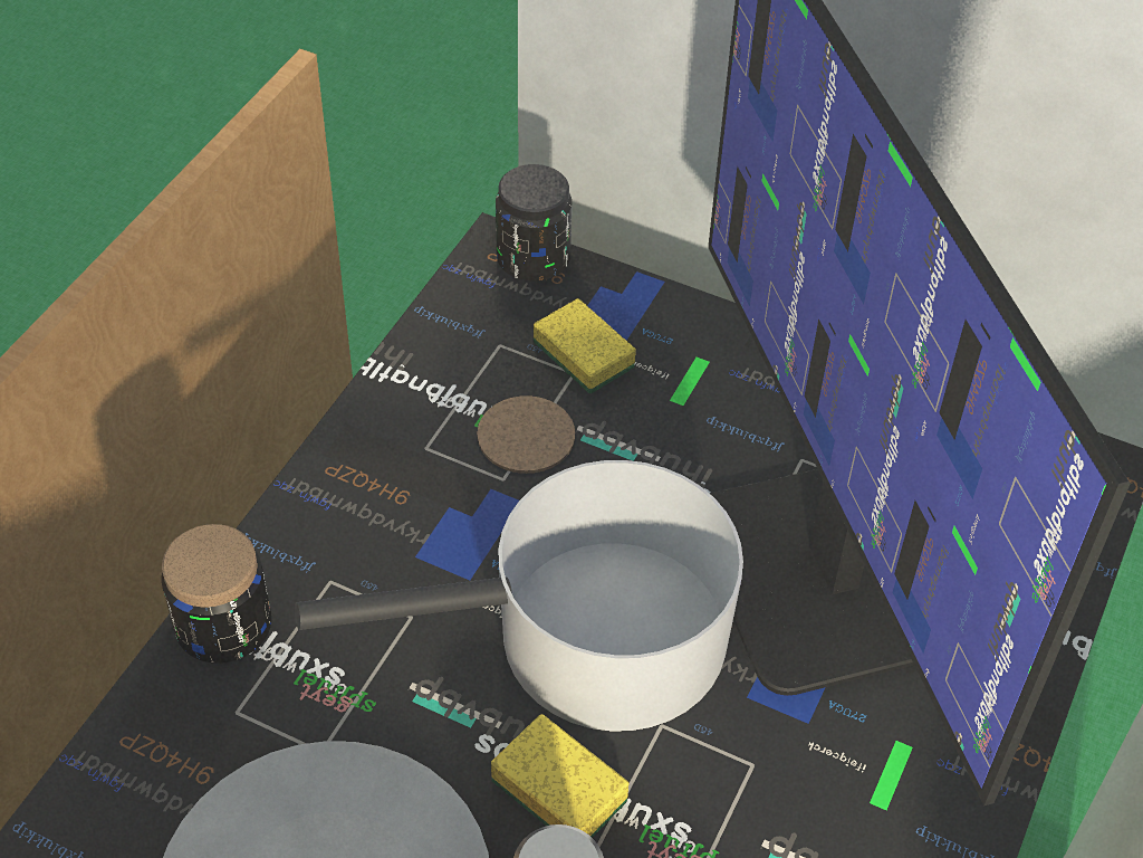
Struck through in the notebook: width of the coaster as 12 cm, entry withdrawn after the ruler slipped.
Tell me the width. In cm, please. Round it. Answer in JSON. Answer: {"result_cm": 9}
